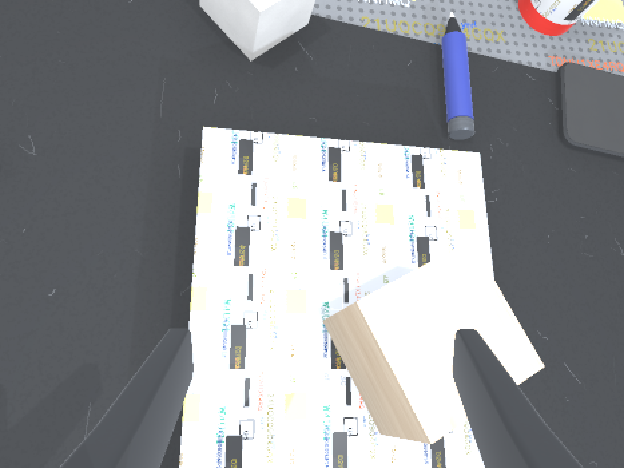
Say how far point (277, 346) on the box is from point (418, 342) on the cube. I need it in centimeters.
I'd say 8 cm.
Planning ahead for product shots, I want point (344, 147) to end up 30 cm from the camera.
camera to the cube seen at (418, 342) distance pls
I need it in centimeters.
I'd say 23.2 cm.
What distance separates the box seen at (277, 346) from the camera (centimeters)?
It's roughly 28.2 cm from the lens.
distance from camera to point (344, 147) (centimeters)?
About 32 cm from the camera.
